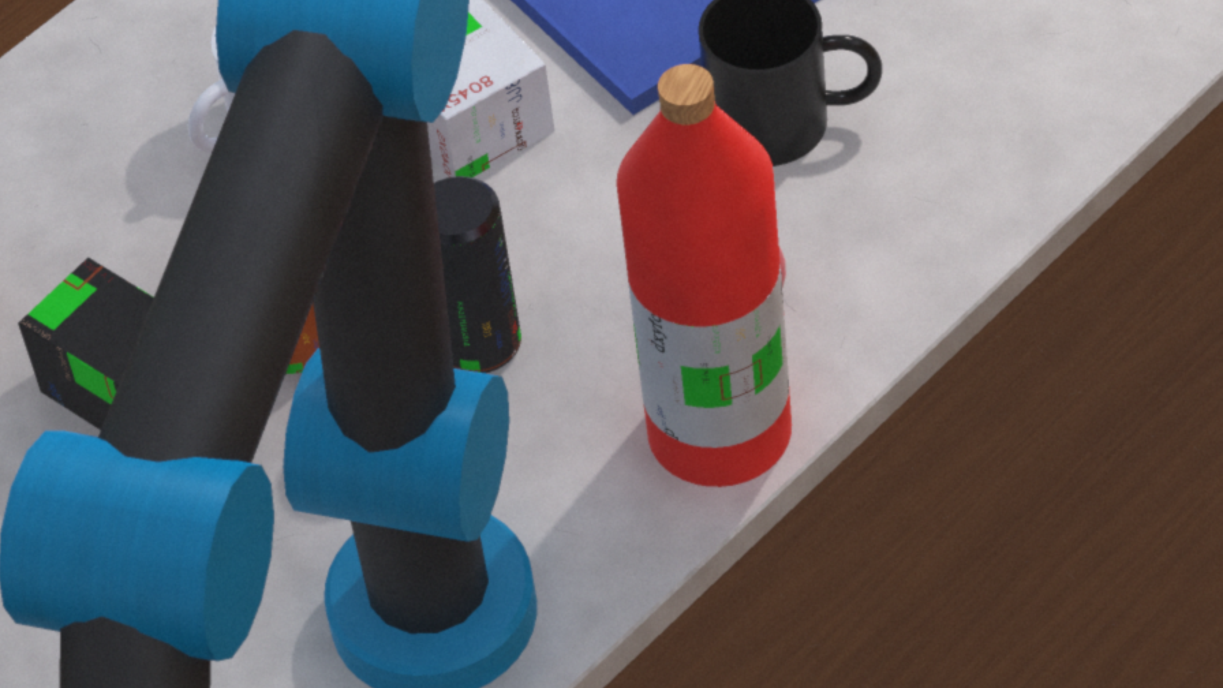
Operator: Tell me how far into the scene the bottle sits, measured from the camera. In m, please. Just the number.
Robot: 2.07
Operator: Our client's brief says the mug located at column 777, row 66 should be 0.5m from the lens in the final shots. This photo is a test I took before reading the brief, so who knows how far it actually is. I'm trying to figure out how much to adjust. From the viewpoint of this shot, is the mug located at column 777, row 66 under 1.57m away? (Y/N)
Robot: N
